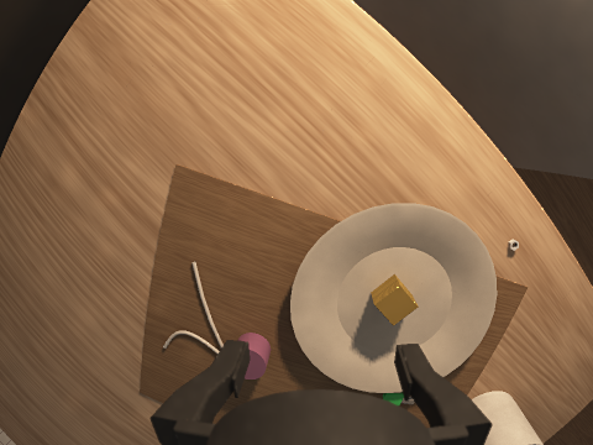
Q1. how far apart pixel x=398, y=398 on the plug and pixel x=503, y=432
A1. 12 cm.

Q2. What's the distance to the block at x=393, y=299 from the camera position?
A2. 28 cm.

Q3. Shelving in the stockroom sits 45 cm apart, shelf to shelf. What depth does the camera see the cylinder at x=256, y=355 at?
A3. 30 cm.

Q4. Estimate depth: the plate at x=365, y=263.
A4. 30 cm.

